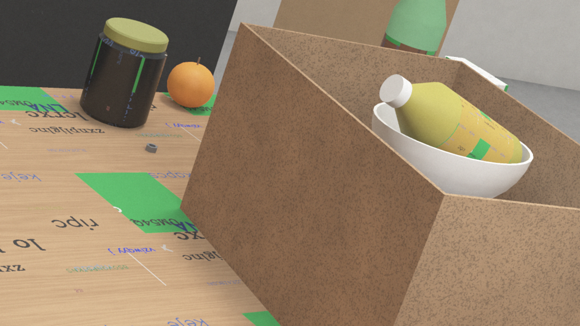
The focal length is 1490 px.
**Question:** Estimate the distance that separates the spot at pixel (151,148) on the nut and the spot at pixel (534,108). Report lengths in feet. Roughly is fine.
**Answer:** Roughly 14 ft in a straight line.

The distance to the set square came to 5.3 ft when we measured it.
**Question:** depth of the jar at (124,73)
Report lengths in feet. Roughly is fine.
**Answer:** It's about 6 ft away.

